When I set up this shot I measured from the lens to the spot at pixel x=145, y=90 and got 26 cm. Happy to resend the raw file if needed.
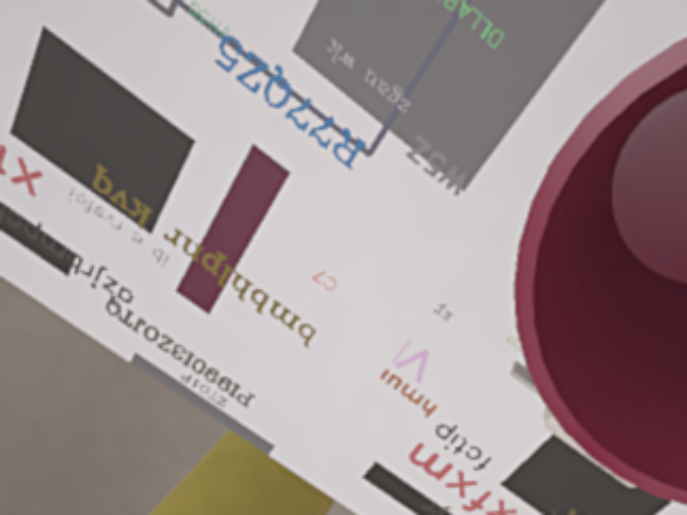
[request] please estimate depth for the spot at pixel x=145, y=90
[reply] 26 cm
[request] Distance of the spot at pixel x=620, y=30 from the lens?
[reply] 19.2 cm
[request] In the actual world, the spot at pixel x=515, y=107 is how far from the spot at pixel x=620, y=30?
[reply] 3.8 cm
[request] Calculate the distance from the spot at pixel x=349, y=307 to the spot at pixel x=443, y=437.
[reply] 6.7 cm
